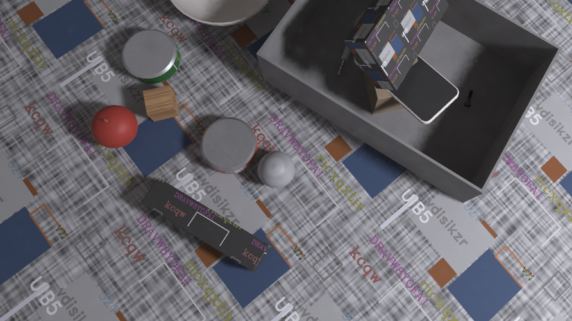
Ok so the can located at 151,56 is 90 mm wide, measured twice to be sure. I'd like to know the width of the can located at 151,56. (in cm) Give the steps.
Actual size ≈ 9.0 cm (as stated)
So the width is 9.0 cm.
